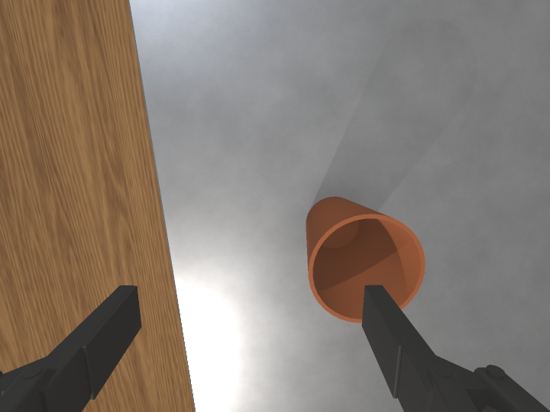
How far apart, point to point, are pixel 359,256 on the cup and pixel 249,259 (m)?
0.109 m
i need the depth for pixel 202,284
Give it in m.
0.341 m
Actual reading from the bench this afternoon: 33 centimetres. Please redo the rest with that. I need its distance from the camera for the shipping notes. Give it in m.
0.33 m
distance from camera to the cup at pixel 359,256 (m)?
0.292 m
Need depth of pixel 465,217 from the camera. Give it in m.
0.322 m
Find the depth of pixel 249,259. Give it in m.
0.325 m
